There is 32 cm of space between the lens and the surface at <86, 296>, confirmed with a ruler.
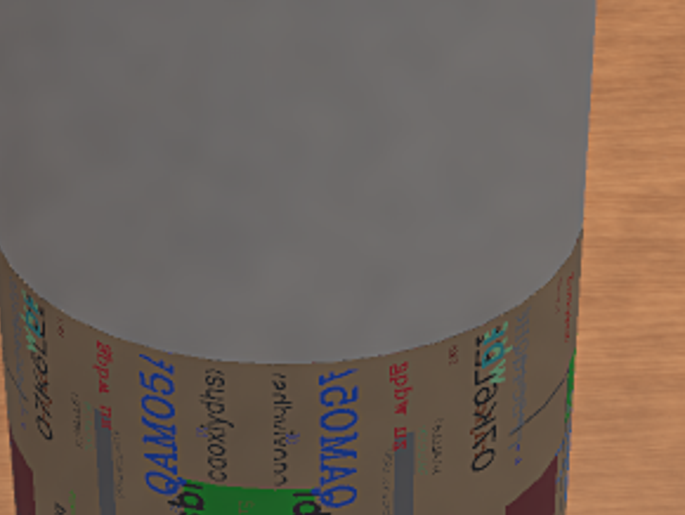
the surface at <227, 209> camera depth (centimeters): 30.4
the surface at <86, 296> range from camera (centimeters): 32
